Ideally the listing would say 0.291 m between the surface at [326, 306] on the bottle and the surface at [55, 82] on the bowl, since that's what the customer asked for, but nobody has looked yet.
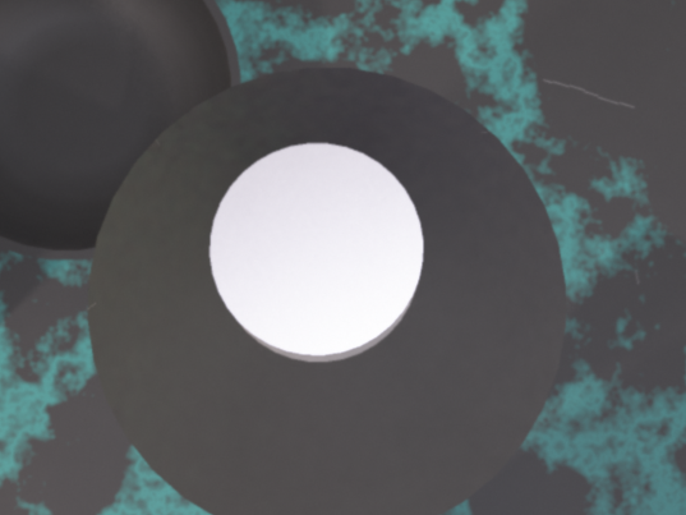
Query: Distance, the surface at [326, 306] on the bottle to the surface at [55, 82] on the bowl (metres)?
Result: Approximately 0.335 m
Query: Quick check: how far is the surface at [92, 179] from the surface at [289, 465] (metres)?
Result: Approximately 0.279 m
